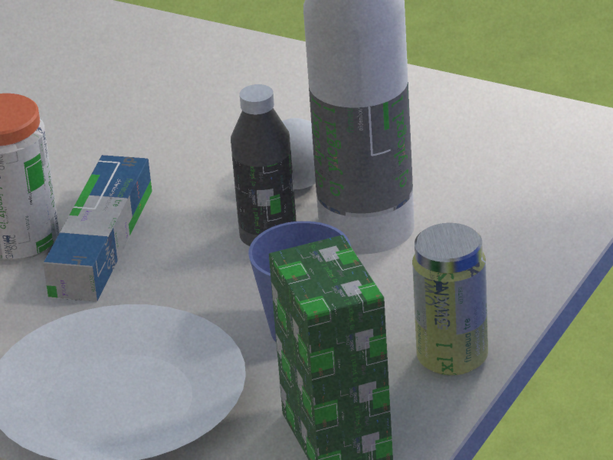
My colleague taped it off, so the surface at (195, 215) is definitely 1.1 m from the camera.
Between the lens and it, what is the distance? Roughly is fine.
1.1 m.

